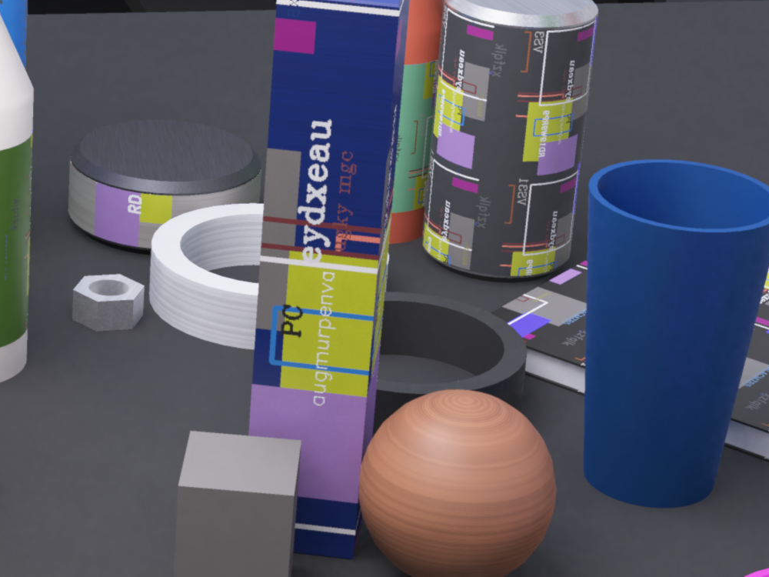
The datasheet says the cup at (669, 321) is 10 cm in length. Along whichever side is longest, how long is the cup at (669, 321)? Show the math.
Actual size ≈ 10.0 cm (from the question)
Answer: 10.0 cm
